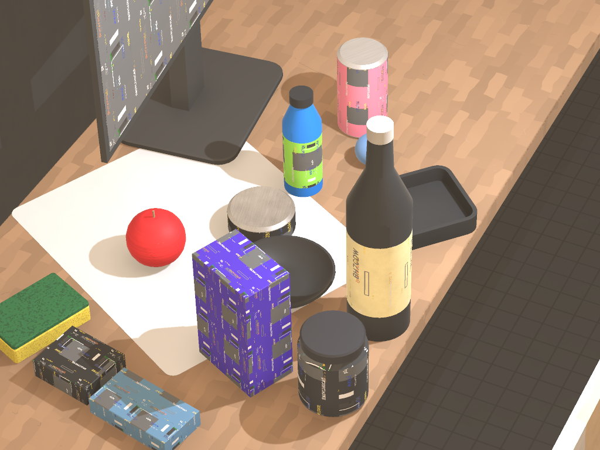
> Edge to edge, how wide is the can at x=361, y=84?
About 0.07m.
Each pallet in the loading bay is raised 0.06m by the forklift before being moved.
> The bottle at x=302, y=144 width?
About 0.05m.
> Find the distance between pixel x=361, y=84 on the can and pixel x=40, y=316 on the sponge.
About 0.53m.
